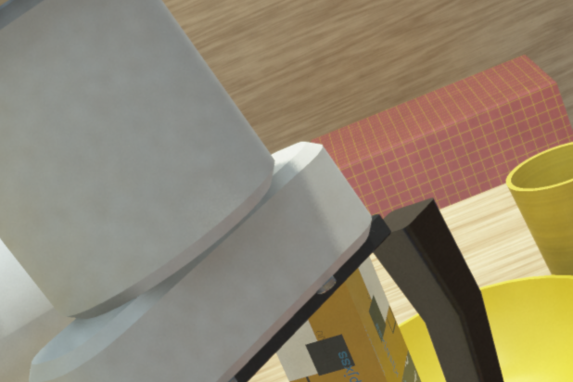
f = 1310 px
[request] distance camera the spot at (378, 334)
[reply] About 538 millimeters from the camera.
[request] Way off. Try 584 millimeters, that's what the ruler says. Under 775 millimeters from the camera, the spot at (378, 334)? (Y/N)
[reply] Y.
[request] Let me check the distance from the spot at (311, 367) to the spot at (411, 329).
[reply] It comes to 257 millimeters.
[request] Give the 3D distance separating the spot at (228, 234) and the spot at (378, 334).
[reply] 306 millimeters
